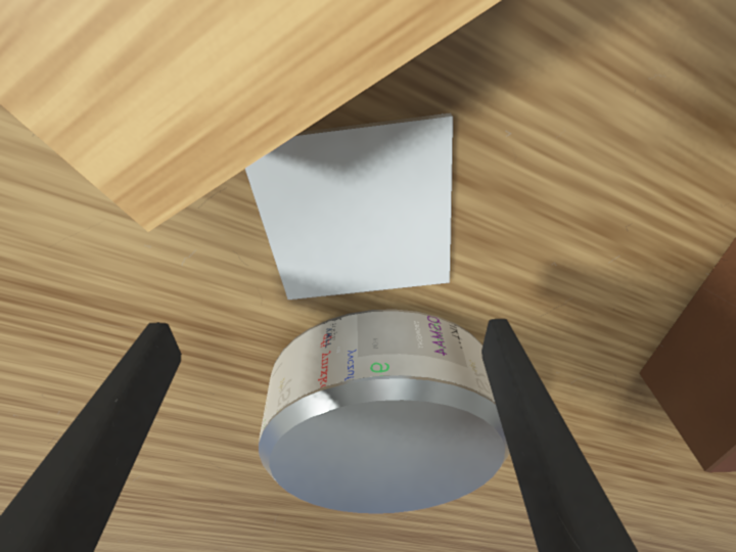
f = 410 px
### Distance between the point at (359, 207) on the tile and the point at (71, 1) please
7.2 centimetres

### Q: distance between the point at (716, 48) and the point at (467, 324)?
9.5 centimetres

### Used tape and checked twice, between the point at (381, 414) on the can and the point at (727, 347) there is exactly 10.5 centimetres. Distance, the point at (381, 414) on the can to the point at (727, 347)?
10.5 centimetres

